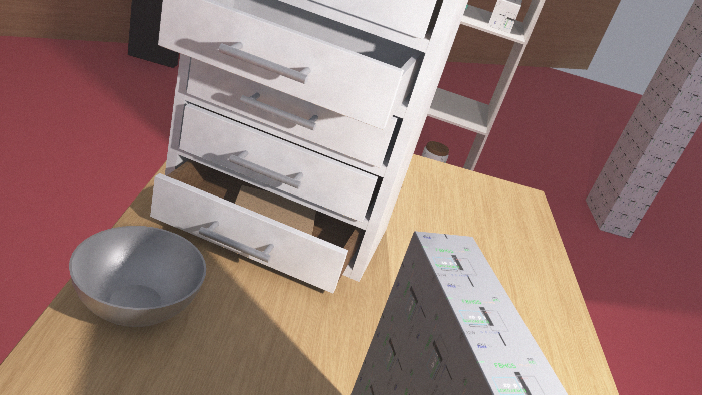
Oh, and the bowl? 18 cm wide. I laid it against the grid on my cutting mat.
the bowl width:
18 cm.
